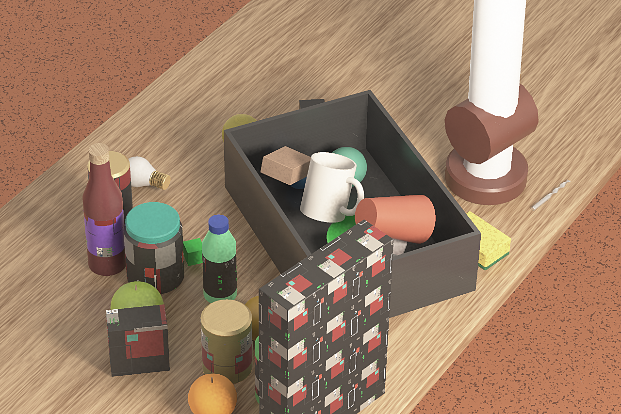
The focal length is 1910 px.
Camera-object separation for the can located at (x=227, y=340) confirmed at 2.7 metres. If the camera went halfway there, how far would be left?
1.35 metres
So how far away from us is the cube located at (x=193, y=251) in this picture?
2.94 metres
